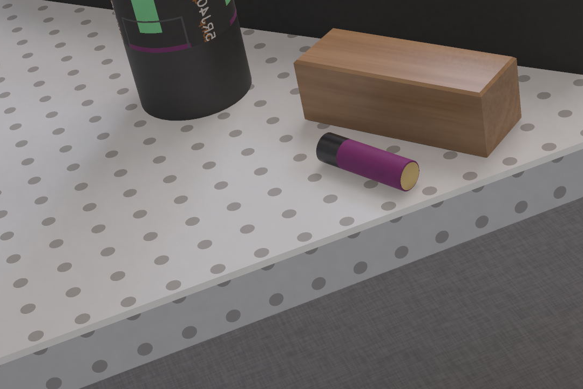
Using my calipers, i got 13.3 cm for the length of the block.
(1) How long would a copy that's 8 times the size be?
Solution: 106.4 cm.
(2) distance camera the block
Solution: 67.5 cm.
